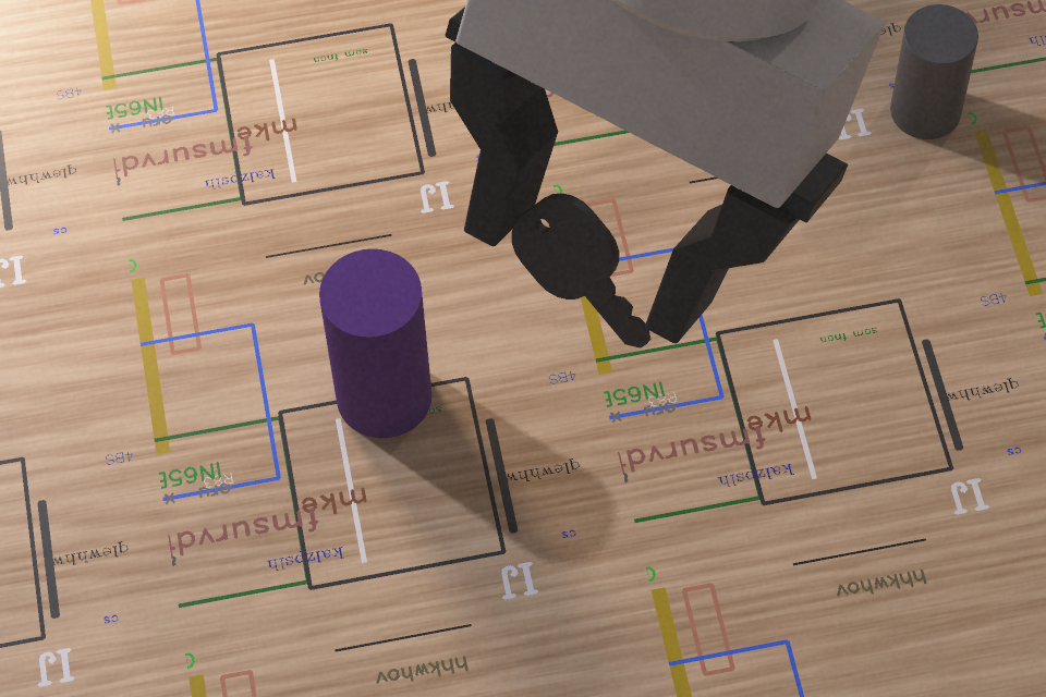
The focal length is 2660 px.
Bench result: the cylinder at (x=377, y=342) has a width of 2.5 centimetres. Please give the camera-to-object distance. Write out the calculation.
Physical span = 2.5 cm, as given
Edges: (329, 348), (425, 338)
Apparent span = sqrt((425 - 329)**2 + (348 - 338)**2) = 97 px
Distance from the camera = focal length * physical span / apparent span = 2660 * 2.5 / 97 = 68.6 cm
